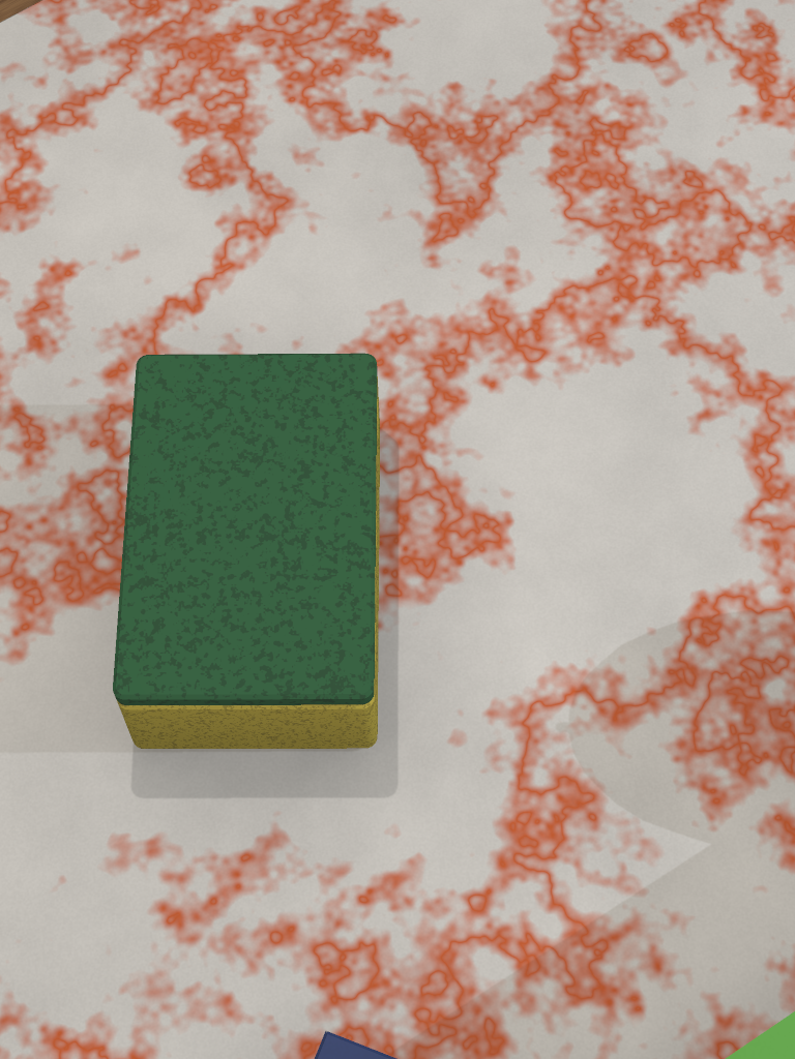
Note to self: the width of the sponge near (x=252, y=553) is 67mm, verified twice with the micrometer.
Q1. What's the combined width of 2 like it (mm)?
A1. 134mm

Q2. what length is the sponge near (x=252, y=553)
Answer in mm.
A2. 108mm

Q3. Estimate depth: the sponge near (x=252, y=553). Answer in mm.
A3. 513mm

